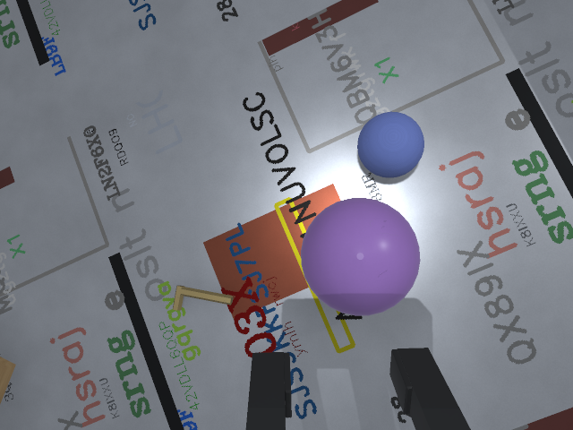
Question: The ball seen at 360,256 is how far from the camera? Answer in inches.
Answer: 8.2

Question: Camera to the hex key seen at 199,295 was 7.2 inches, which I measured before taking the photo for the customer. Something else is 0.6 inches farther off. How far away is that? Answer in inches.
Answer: 7.8

